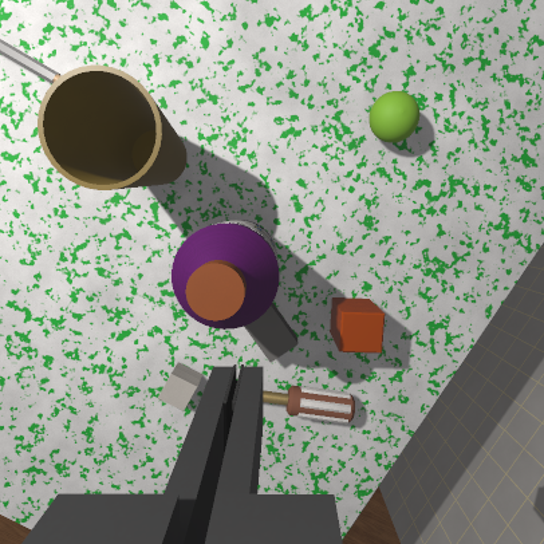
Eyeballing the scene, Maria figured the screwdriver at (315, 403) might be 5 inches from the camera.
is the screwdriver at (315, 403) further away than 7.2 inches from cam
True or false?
True
